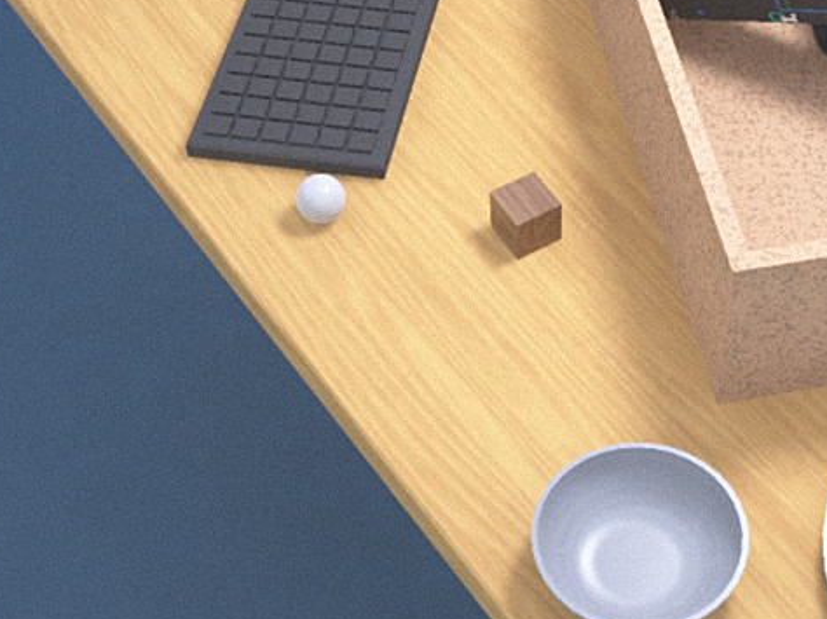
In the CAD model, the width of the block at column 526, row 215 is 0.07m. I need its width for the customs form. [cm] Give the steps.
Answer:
True size = 7.0 cm (from the question)
No estimate is needed, so the answer is 7.0 cm.
